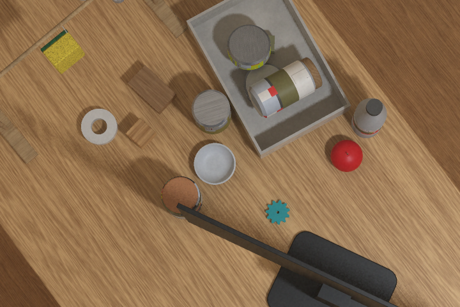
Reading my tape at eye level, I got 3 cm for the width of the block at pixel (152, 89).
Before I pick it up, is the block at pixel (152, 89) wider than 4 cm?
No.
